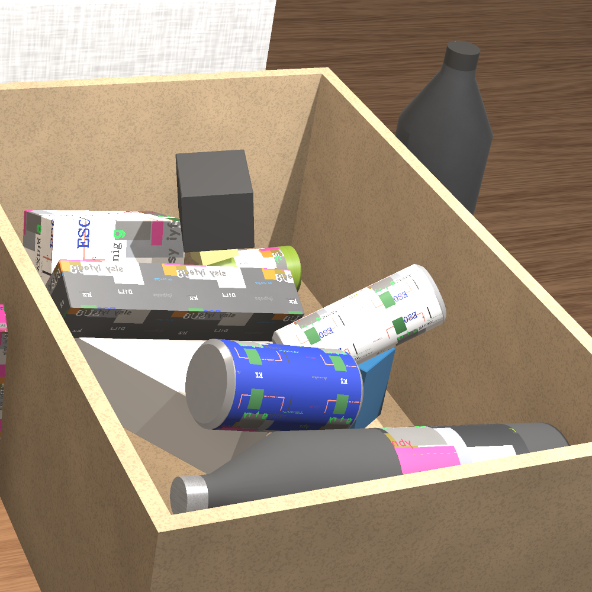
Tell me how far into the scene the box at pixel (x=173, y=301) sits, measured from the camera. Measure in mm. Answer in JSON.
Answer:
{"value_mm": 1252}
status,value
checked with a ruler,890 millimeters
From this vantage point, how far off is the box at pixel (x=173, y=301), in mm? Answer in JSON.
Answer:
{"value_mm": 890}
